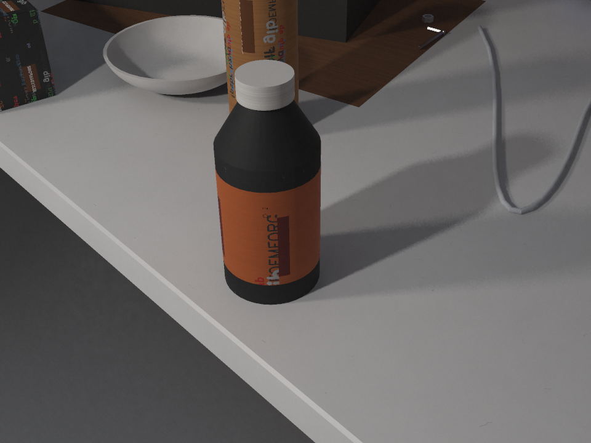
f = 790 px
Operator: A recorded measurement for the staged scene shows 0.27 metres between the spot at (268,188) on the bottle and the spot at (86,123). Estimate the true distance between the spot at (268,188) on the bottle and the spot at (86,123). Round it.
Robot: 0.27 metres.
